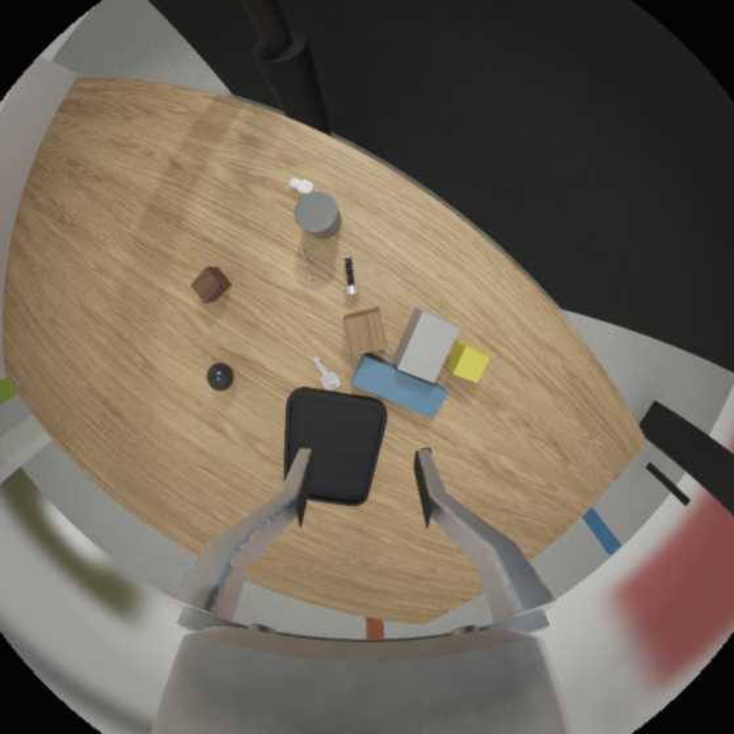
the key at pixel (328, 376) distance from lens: 402 mm
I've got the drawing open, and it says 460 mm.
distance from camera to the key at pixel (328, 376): 460 mm
